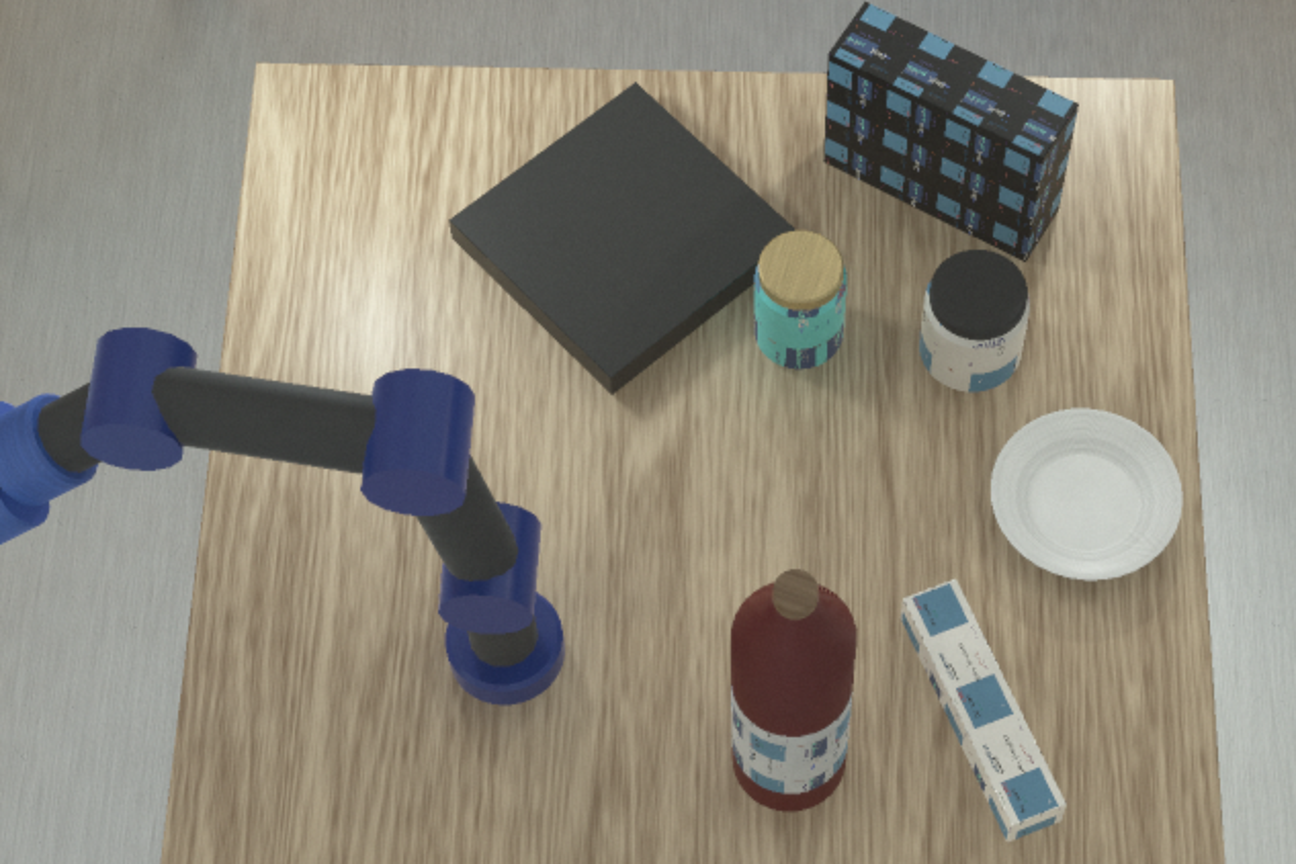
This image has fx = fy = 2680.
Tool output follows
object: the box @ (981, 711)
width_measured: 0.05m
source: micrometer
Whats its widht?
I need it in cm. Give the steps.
Physical size = 5.0 cm (given)
There's nothing to calculate: the width is 5.0 cm.
